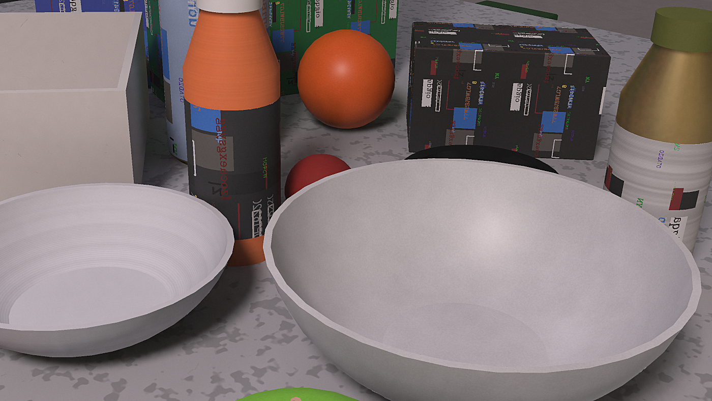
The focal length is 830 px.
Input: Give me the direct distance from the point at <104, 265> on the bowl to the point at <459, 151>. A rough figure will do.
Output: 9in
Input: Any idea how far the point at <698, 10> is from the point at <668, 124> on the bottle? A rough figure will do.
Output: 2in
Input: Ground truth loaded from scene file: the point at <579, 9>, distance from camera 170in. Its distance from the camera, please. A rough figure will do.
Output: 170in
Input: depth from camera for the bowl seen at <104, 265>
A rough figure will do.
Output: 16in
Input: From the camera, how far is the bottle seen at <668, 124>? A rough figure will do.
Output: 15in
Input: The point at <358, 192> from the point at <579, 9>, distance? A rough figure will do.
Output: 165in
